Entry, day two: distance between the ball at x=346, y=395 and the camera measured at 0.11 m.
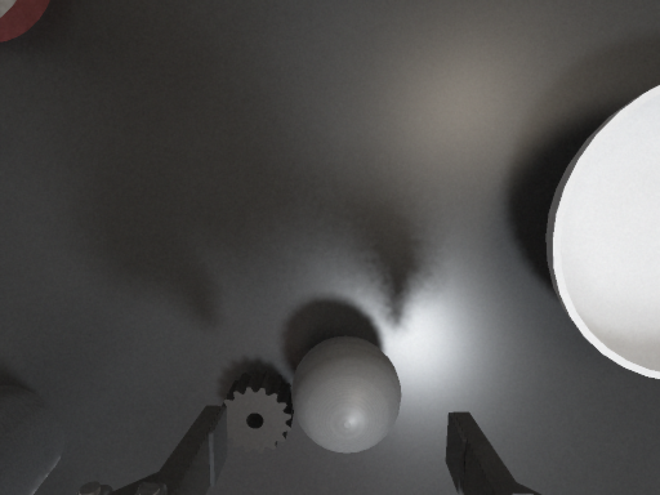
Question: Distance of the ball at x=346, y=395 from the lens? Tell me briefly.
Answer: 0.11 m.

